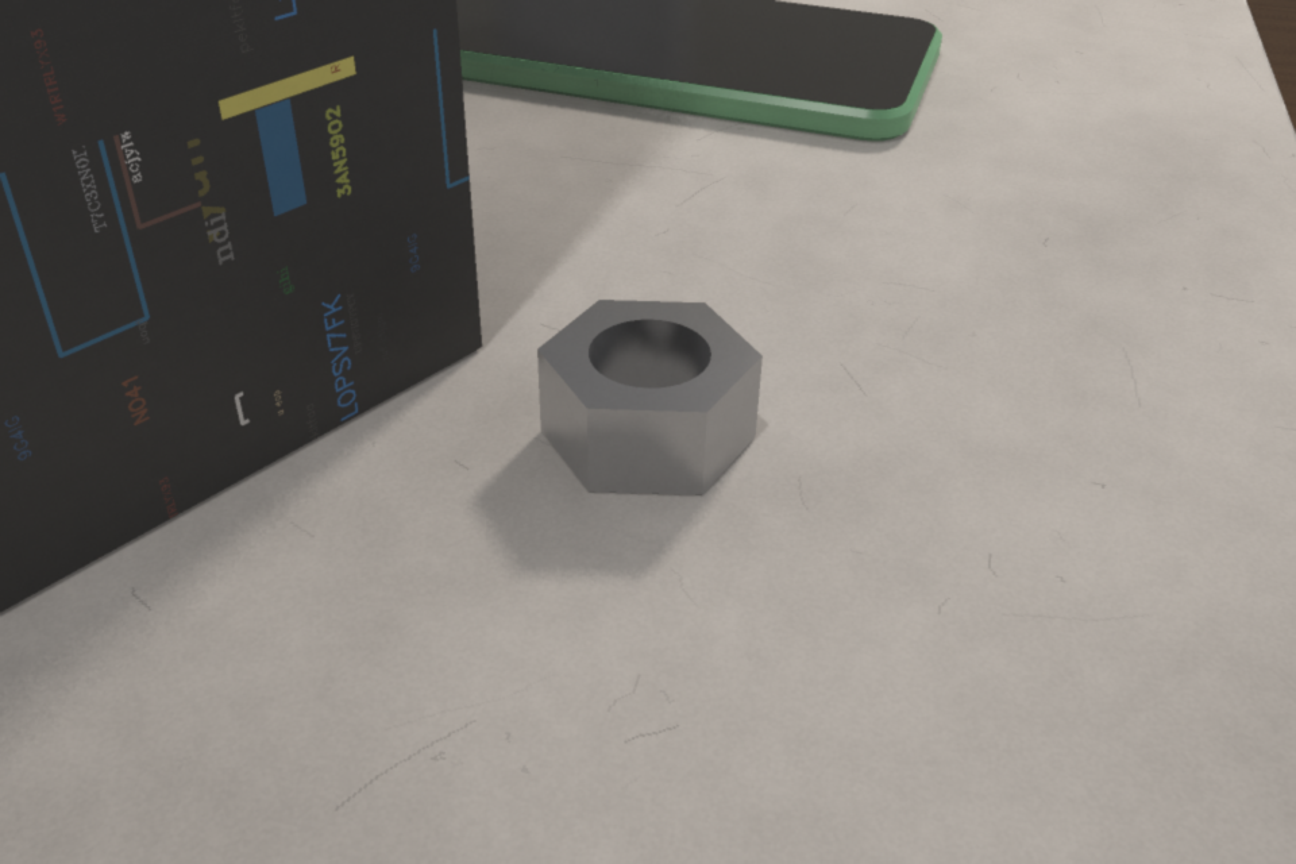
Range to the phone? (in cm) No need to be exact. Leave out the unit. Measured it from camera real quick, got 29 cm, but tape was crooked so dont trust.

33

